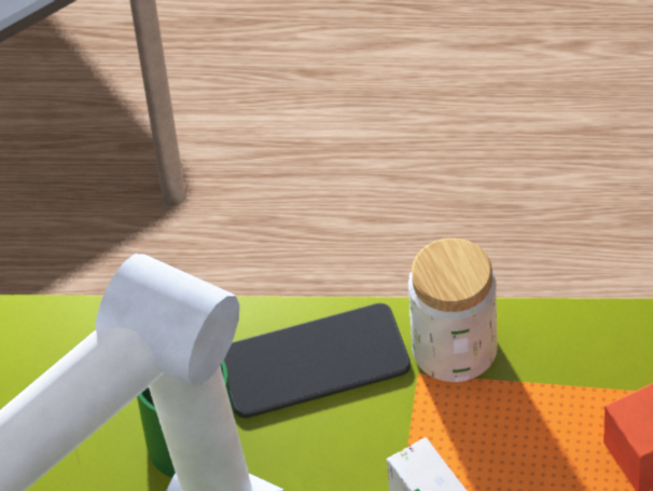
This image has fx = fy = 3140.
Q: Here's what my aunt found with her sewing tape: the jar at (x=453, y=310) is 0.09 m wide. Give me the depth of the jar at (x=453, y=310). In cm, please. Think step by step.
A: Actual size = 9.0 cm, as given
Endpoints: (410, 310), (496, 310)
Size in pixels = 496 - 410 = 86 px
Depth = focal length * actual size / size in pixels = 3140 * 9.0 / 86 = 328.6 cm
